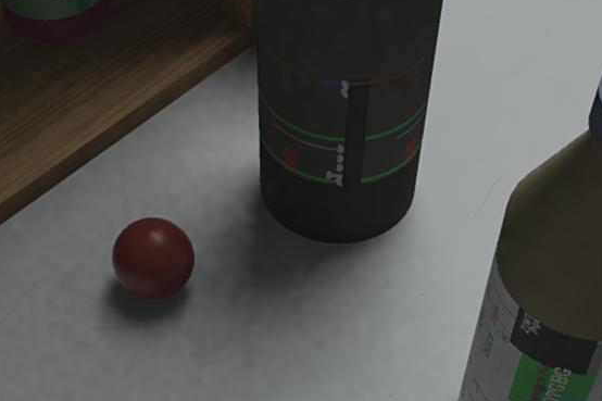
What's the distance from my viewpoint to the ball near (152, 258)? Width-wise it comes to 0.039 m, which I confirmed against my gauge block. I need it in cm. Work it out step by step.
Physical size = 3.9 cm, as given
Opposite edges: (112, 258), (193, 258)
Size in pixels = 193 - 112 = 81 px
Focal length ≈ 1120 px
Depth = focal length × physical size / size in pixels = 1120 × 3.9 / 81 = 53.9 cm
